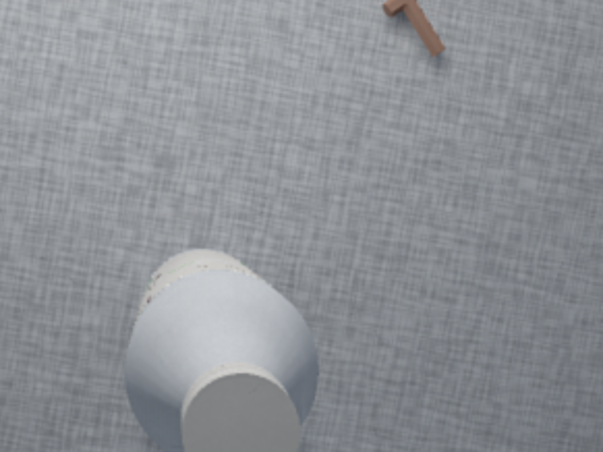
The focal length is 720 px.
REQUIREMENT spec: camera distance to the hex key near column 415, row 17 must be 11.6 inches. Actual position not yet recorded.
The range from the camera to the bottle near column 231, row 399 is 7.1 inches.
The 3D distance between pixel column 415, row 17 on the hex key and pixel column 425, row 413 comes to 8.6 inches.
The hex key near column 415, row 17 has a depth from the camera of 15.8 inches.
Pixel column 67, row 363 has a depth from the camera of 14.9 inches.
